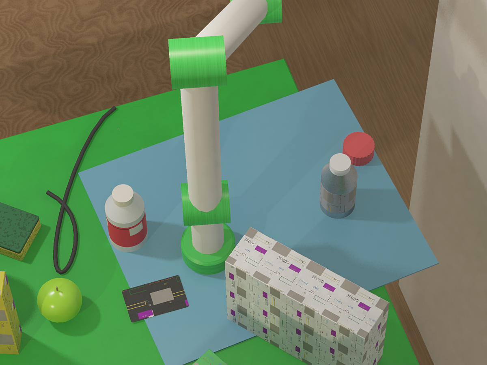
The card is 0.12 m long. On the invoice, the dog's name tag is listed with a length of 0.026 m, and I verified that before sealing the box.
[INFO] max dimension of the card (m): 0.12
